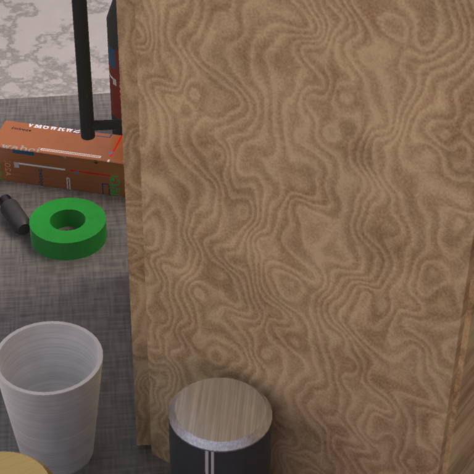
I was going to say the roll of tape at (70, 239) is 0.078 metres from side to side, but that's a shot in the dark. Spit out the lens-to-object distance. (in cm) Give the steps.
True span ≈ 6.7 cm
Edges: (29, 228), (106, 228)
Span in pixels = 106 − 29 = 77 px
Focal length ≈ 1340 px
Depth = focal length × true span ÷ span in pixels = 1340 × 6.7 ÷ 77 = 116.6 cm
